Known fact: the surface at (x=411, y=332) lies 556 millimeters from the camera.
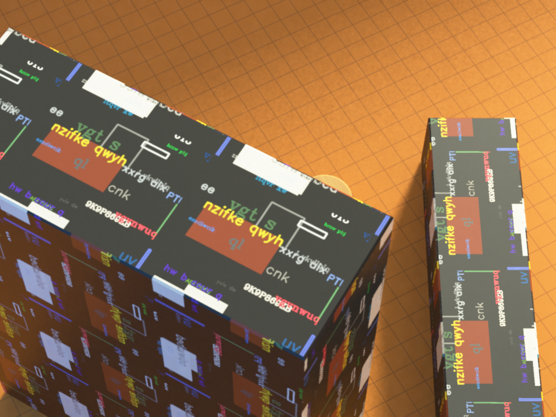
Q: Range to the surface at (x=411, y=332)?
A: Depth: 556 millimeters.
